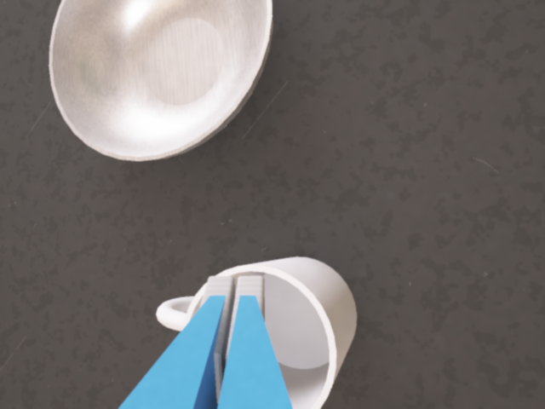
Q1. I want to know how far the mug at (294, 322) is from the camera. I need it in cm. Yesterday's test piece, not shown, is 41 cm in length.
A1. 26.7 cm

